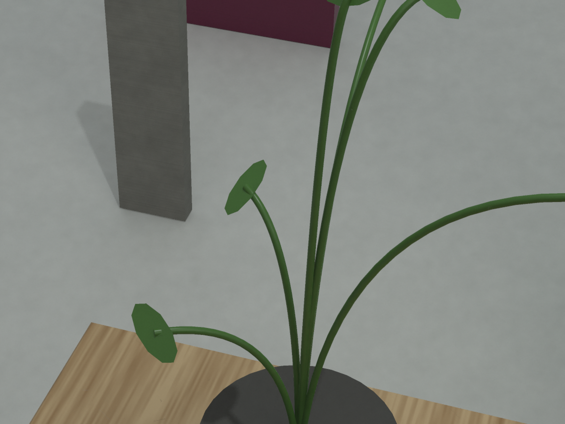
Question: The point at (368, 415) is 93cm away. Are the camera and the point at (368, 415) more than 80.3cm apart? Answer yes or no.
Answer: Yes

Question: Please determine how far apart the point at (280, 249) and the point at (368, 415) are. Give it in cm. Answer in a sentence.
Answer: It comes to 17.2cm.

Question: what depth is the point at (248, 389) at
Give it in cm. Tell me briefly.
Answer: 94.7cm.

